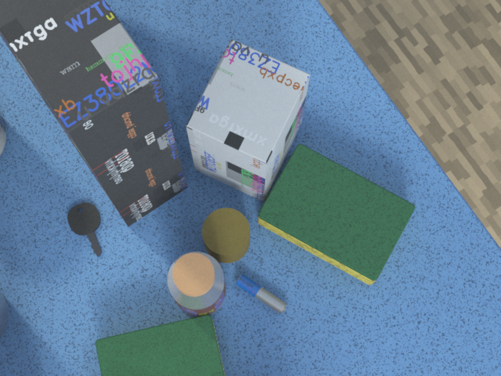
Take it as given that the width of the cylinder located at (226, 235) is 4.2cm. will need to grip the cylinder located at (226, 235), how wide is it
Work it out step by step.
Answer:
Actual span = 4.2 cm, as given
No estimate is needed, so the answer is 4.2 cm.
